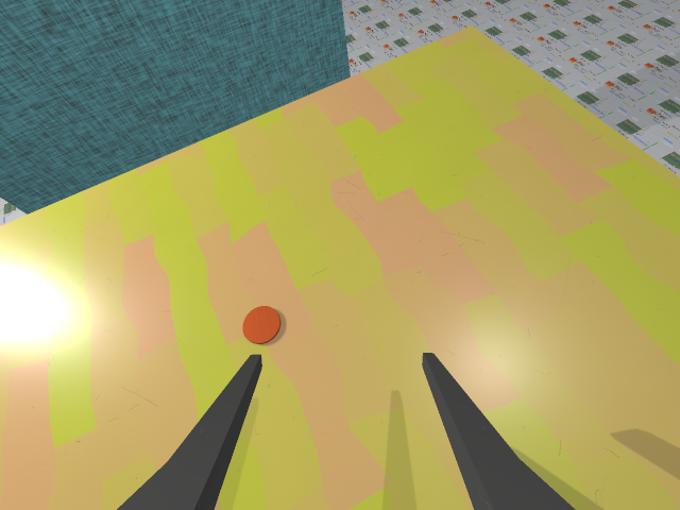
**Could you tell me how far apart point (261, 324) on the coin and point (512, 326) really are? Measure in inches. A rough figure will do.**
Roughly 5 inches.

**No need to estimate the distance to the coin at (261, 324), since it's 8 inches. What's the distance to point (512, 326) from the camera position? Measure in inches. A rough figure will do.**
The depth is 7 inches.

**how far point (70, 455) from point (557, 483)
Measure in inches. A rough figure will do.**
9 inches

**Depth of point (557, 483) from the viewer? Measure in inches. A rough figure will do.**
The camera is 6 inches from point (557, 483).

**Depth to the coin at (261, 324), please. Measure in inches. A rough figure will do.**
The answer is 8 inches.

